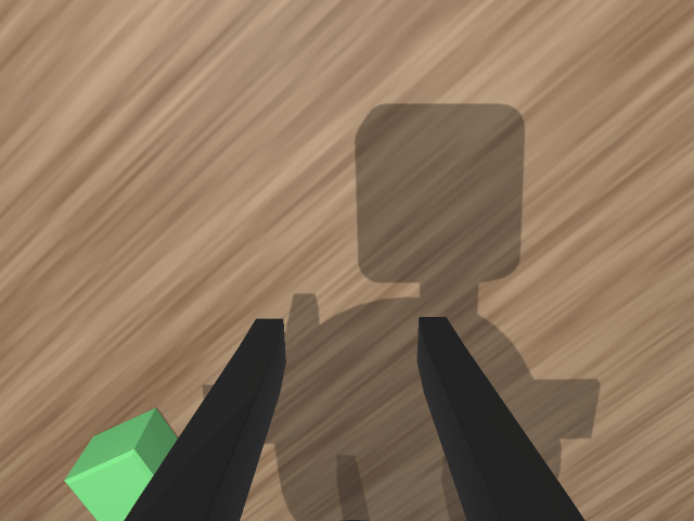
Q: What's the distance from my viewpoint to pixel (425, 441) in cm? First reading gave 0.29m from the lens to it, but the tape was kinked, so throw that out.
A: 24.8 cm.
